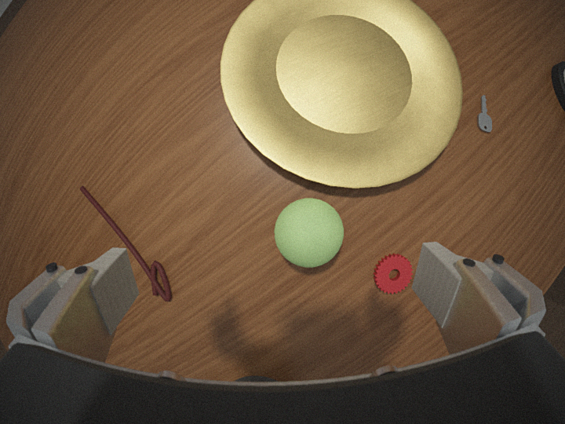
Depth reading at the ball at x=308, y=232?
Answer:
approx. 18.8 centimetres
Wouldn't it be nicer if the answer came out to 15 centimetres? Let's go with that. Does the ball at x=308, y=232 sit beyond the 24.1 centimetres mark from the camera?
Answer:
no
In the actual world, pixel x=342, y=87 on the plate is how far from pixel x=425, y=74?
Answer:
approx. 9.2 centimetres
